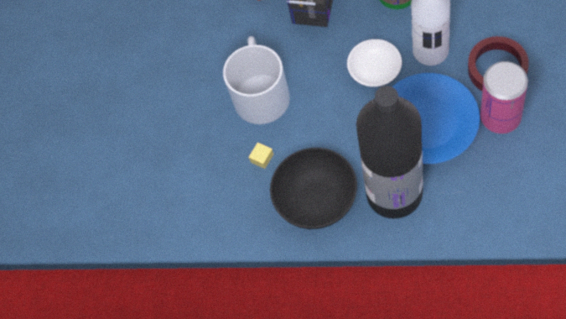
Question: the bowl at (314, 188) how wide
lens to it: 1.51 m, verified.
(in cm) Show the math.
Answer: Depth = 151.0 cm (from the question)
Edges: (270, 188), (356, 188)
Size in the image = 356 - 270 = 86 px
Focal length ~ 1000 px
Physical size = depth * size in the image / focal length = 151.0 * 86 / 1000 = 13.0 cm
